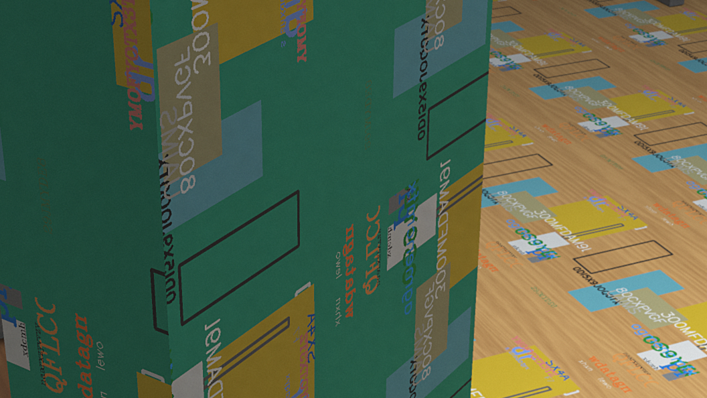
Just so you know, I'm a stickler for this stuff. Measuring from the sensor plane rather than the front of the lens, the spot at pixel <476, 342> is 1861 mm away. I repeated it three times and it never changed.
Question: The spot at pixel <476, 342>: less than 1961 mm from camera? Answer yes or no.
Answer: Yes.

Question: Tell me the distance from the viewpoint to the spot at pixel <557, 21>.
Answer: 2951 mm.

